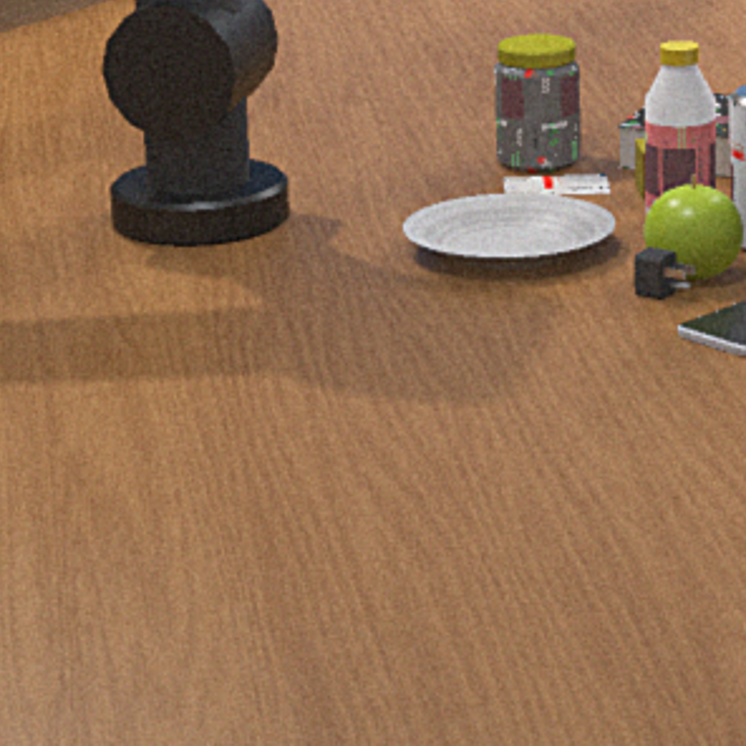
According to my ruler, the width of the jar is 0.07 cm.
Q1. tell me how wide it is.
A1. Roughly 0.07 m. The 0.07 cm figure must have the wrong number or unit.

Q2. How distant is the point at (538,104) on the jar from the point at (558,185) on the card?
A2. 0.07 m

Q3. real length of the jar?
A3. around 0.11 m

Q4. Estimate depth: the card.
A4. Estimated at 2.44 m.

